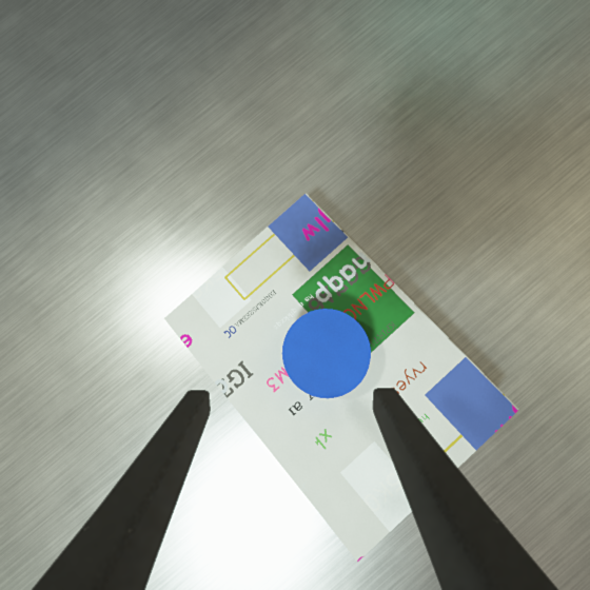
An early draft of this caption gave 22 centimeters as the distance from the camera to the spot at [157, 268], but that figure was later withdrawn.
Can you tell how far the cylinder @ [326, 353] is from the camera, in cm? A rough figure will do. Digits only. 18
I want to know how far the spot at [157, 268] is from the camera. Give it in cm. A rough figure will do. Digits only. 25
